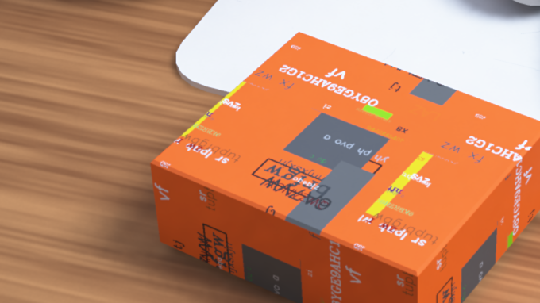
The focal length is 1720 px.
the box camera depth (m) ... 0.438
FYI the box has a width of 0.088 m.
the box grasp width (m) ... 0.088
